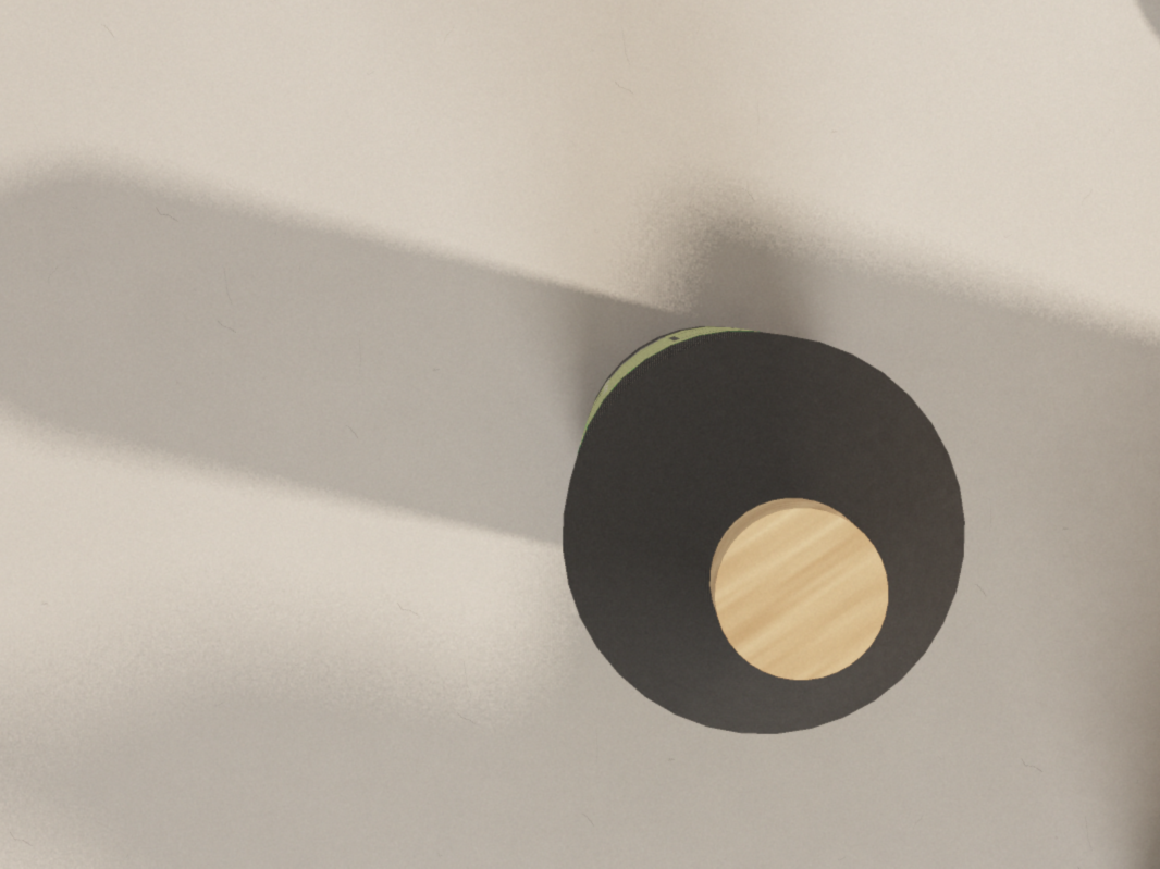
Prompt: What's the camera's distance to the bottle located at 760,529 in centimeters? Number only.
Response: 30

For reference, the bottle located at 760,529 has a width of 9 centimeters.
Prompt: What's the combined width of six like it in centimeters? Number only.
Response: 54

